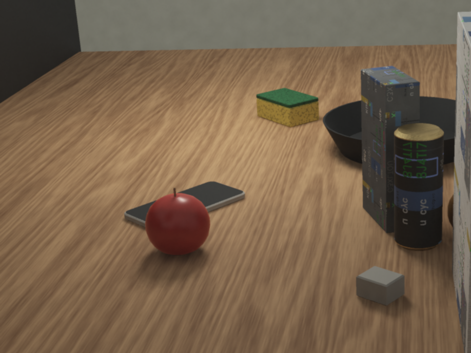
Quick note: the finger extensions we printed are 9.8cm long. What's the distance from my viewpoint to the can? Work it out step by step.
Physical size ≈ 14.0 cm
Opposite edges: (418, 123), (418, 250)
Size in the image = 250 − 123 = 127 px
Focal length ≈ 930 px
Distance from the camera = focal length × physical size / size in the image = 930 × 14.0 / 127 = 102.5 cm
